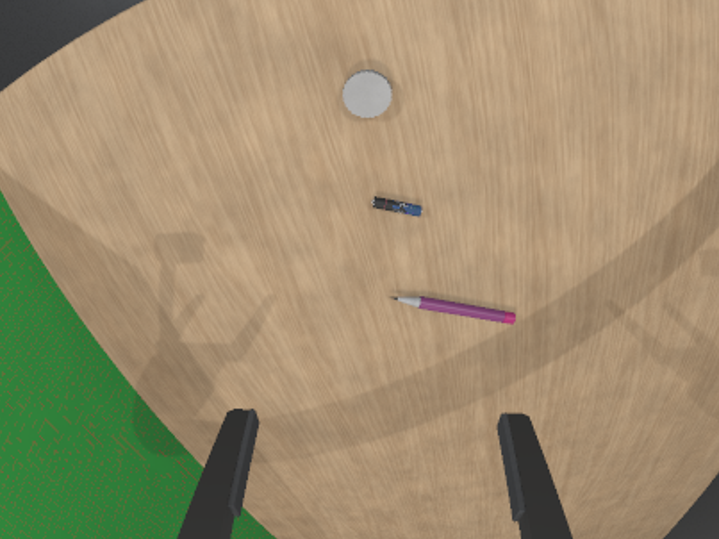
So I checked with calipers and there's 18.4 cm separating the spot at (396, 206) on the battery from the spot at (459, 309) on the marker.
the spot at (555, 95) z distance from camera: 44.7 cm
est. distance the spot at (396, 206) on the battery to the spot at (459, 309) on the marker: 18.4 cm
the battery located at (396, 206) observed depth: 53 cm
